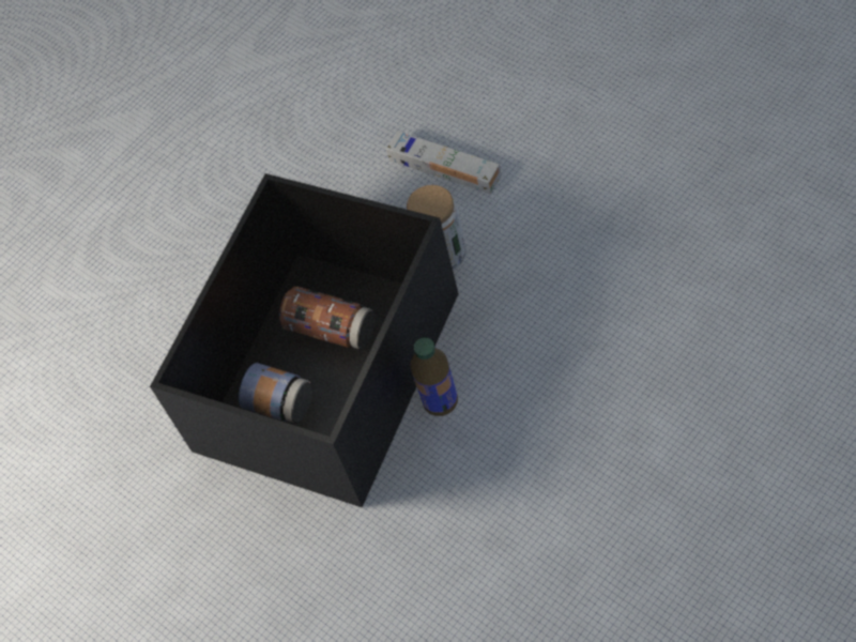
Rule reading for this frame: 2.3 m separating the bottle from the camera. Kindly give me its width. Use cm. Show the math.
Depth ≈ 230.0 cm, as given
Edges: (415, 382), (451, 371)
Size in pixels = √((451 - 415)² + (382 - 371)²) = 38 px
Focal length ≈ 1510 px
Physical size = depth · size in pixels / focal length = 230.0 · 38 / 1510 = 5.8 cm
